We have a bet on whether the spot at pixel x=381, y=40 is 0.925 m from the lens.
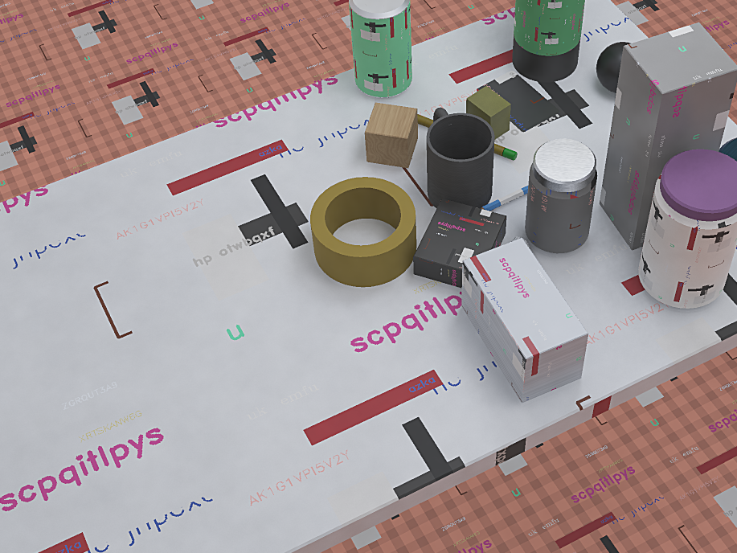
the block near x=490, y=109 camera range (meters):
1.277
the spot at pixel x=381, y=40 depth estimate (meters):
1.281
